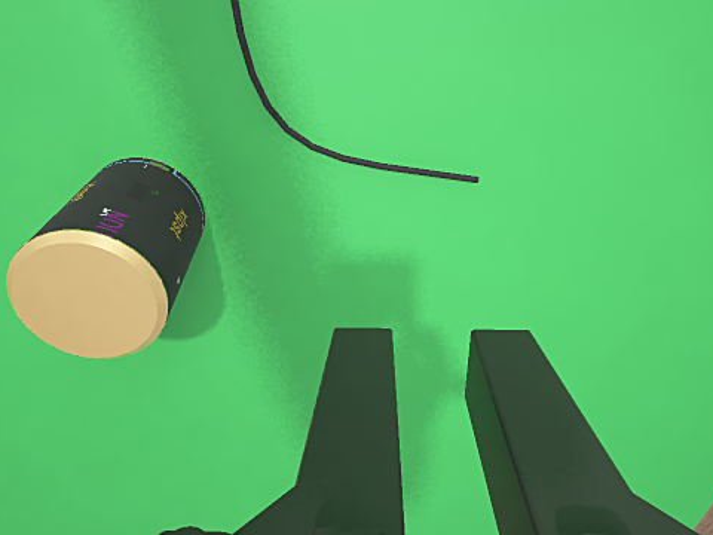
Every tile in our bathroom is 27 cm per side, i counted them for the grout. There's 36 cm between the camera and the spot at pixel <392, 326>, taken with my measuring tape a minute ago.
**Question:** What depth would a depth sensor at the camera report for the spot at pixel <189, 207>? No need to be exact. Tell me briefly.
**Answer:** Depth: 28 cm.

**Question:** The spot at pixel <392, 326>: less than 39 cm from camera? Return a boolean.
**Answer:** true

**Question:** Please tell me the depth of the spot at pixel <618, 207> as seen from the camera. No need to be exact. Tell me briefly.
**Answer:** It's 33 cm away.

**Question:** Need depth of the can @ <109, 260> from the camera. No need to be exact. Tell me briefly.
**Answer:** That's 21 cm.

